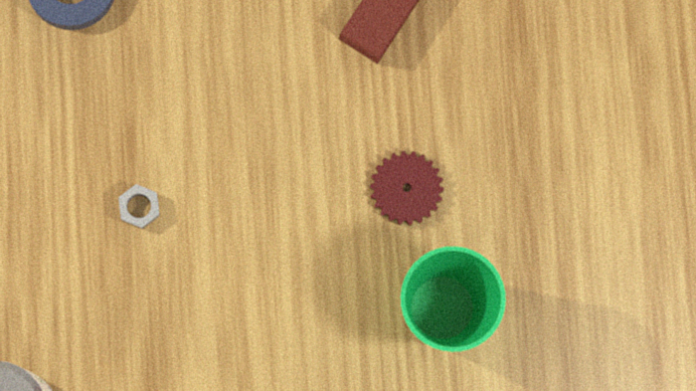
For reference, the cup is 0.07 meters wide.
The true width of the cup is 0.07 meters.
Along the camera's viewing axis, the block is 1.75 meters out.
